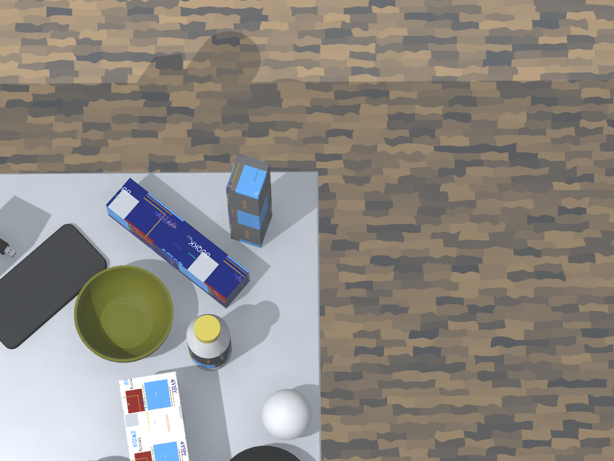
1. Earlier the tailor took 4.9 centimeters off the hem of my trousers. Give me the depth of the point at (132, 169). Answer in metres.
3.51 metres
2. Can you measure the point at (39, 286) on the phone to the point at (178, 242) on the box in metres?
0.17 metres
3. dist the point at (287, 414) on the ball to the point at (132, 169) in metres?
1.17 metres
